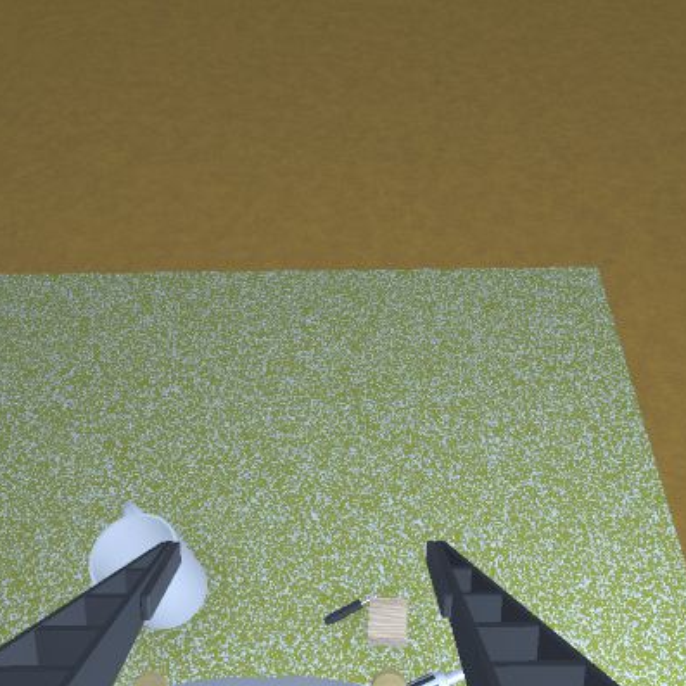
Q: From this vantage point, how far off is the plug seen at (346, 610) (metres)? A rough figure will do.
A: 0.57 metres
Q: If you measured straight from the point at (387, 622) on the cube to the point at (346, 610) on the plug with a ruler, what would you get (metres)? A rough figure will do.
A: 0.05 metres
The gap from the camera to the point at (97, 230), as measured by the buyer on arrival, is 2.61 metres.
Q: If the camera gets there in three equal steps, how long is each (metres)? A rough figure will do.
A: 0.87 metres
